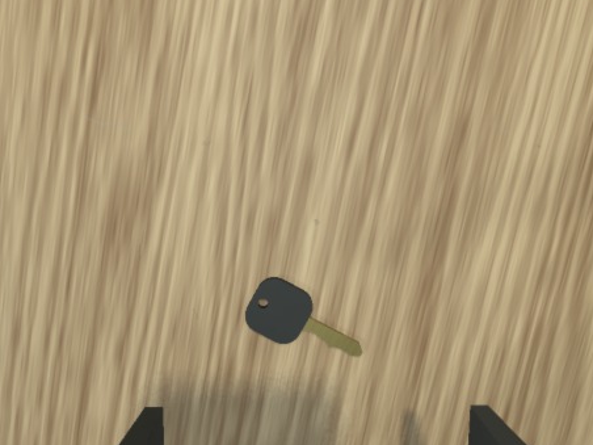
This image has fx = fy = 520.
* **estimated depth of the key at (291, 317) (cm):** 21.2
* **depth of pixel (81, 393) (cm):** 22
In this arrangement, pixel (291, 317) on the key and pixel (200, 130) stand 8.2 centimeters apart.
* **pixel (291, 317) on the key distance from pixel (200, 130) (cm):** 8.2
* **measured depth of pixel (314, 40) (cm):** 19.6
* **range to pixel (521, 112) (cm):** 20.2
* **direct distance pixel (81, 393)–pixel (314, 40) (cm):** 17.1
